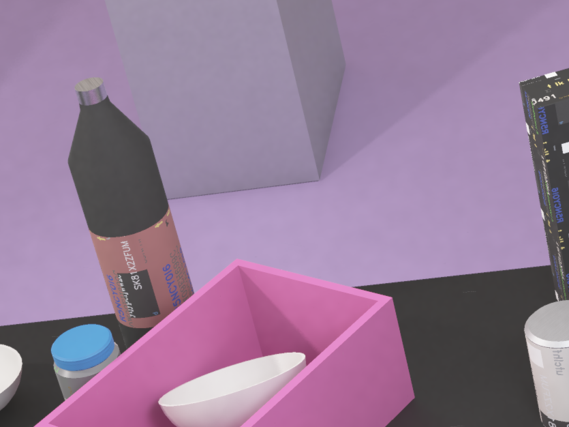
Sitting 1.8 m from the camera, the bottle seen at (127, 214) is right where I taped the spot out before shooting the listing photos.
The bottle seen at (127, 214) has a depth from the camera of 1.8 m.
